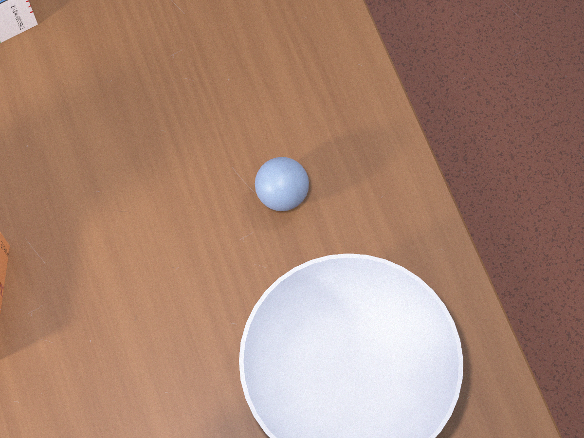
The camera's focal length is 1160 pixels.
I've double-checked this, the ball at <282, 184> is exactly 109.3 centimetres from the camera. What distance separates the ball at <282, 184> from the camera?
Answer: 109.3 centimetres.
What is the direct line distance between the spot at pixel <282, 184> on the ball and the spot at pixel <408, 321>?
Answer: 17.4 centimetres.
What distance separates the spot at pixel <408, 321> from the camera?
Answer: 108 centimetres.
